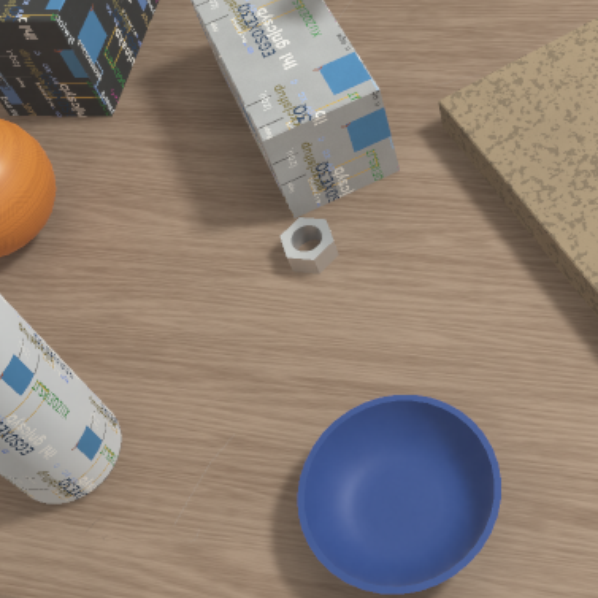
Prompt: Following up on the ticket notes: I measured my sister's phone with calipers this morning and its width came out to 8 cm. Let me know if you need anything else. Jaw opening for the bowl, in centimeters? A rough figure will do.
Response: 9

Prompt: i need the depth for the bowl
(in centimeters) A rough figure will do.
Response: 43

